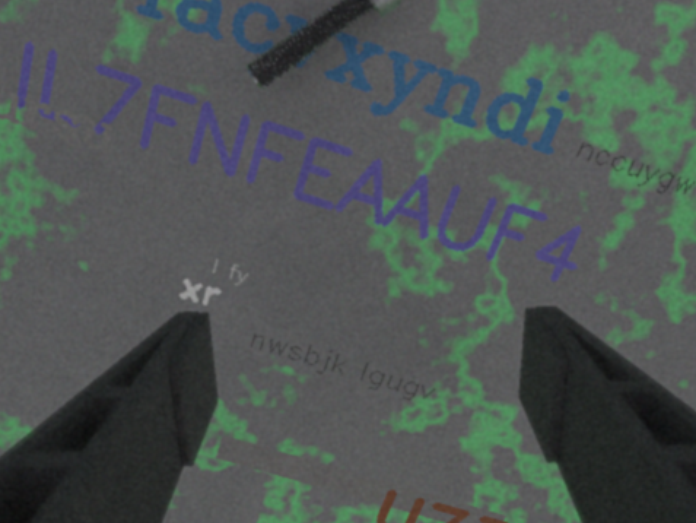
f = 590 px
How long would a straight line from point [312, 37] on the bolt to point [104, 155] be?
5.2 cm
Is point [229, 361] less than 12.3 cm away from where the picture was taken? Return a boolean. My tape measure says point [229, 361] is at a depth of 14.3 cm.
False
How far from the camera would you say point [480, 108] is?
12.1 cm
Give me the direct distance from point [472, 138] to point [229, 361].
7.6 cm
